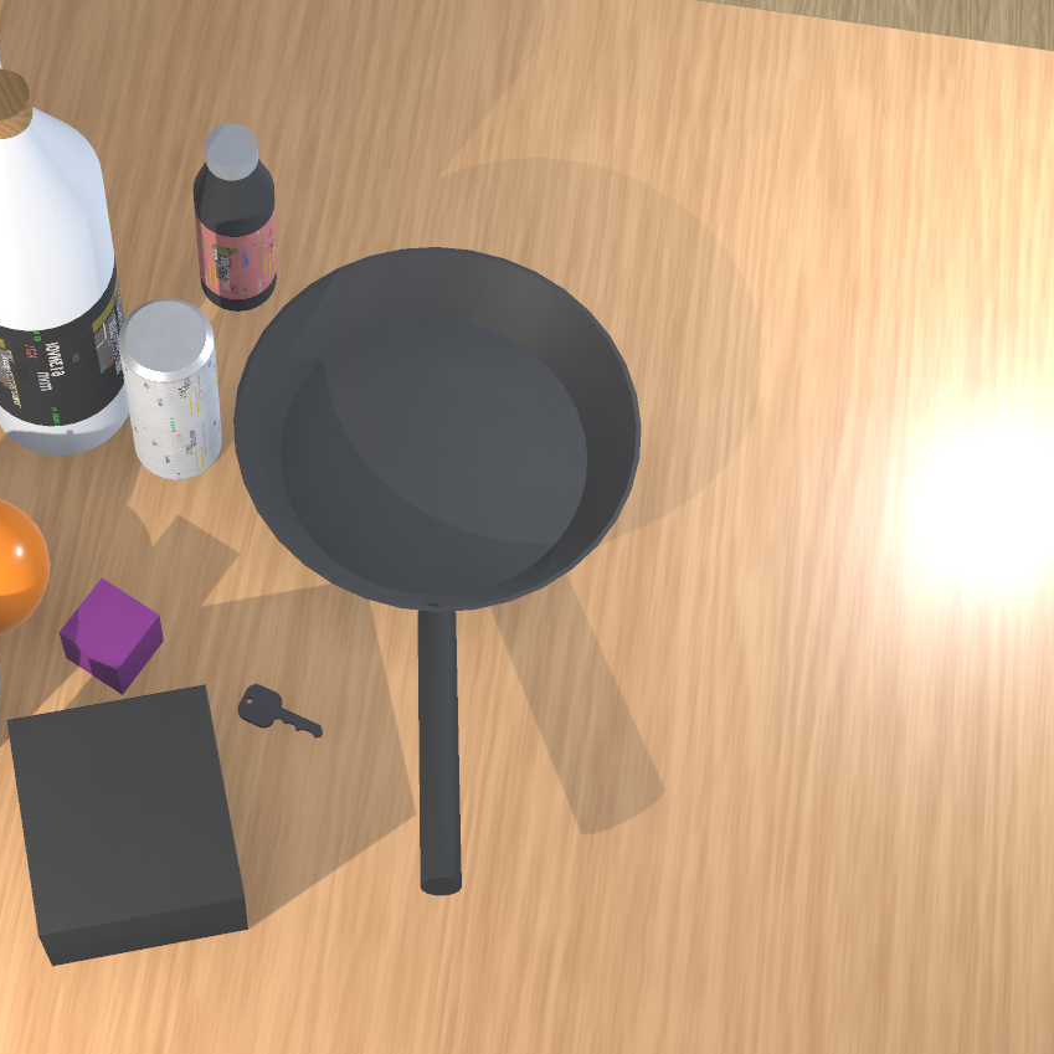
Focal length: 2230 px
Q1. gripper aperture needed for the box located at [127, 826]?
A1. Around 109 mm across.

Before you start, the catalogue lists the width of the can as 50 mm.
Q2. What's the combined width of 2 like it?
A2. Going by the figure you gave, it's 100 mm.

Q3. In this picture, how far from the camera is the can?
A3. The camera is 1228 mm from the can.

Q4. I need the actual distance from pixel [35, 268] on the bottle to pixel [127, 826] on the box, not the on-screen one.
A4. 296 mm

